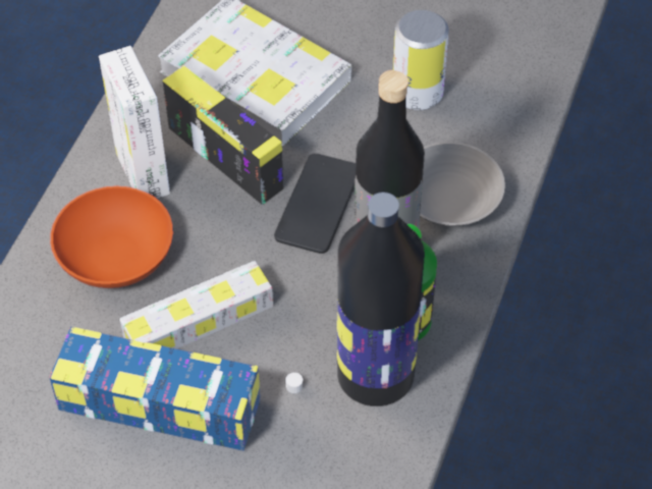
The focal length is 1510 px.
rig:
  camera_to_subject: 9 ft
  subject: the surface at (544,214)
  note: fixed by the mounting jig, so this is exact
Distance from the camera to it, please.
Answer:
9 ft.
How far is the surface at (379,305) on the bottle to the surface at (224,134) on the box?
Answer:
Roughly 1.3 ft.
